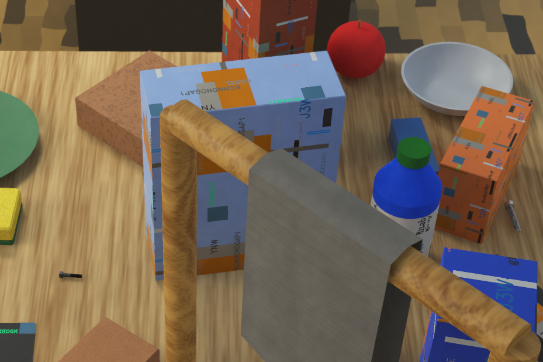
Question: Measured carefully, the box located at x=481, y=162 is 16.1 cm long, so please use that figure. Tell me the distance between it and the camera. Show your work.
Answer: True span = 16.1 cm (your figure)
Edges: (447, 232), (511, 95)
Span in pixels = √((511 - 447)² + (232 - 95)²) = 151 px
Focal length ≈ 1180 px
Distance from the camera = focal length × true span / span in pixels = 1180 × 16.1 / 151 = 125.8 cm
